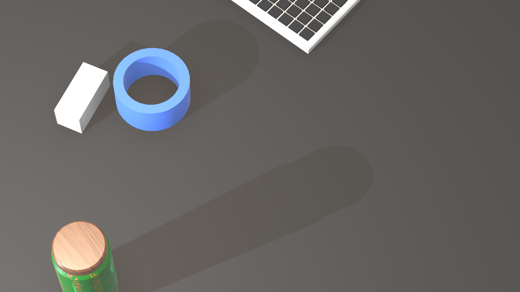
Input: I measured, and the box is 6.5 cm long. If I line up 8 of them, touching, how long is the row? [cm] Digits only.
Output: 52
